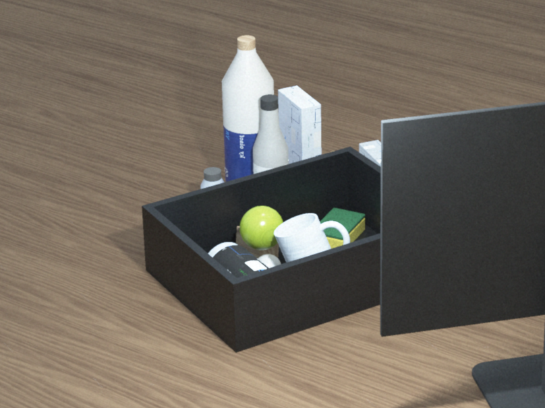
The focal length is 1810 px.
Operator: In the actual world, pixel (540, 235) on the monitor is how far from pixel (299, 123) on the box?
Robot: Around 0.74 meters
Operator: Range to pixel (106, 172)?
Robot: Around 3.29 meters
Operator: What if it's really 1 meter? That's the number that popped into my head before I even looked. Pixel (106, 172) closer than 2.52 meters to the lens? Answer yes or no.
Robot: No
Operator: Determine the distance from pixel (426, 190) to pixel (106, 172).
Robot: Around 1 meter
